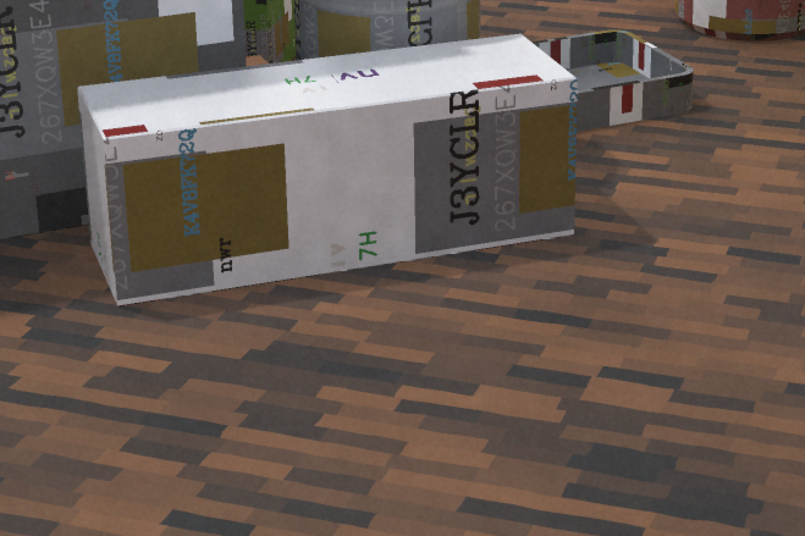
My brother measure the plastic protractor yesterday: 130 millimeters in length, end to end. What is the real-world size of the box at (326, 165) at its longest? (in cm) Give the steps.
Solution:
Depth ≈ 75.9 cm
Edges: (86, 197), (575, 139)
Span in pixels = sqrt((575 - 86)^2 + (197 - 139)^2) = 492 px
Focal length ≈ 1880 px
Physical span = depth * span in pixels / focal length = 75.9 * 492 / 1880 = 19.9 cm
